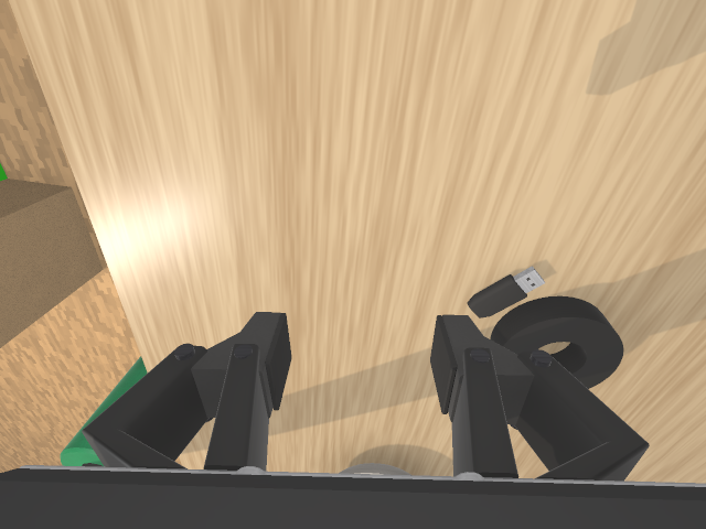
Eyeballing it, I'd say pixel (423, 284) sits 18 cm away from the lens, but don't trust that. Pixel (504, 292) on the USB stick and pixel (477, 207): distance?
5.5 cm
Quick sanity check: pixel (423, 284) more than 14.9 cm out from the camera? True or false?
true
